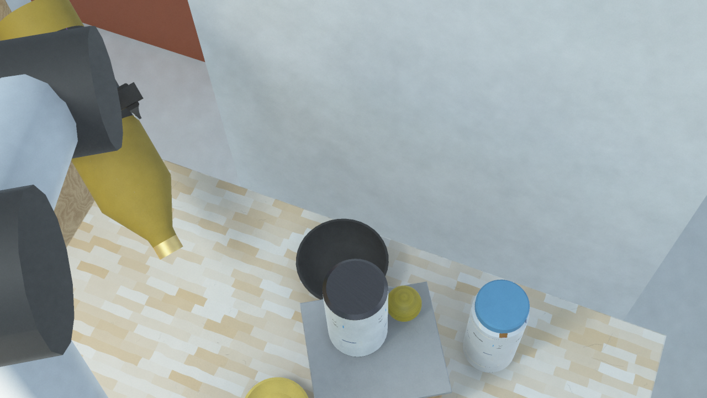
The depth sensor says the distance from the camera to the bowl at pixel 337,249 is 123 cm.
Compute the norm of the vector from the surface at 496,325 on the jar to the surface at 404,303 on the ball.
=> It comes to 10.7 cm.
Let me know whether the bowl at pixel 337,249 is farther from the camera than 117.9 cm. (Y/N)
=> Y
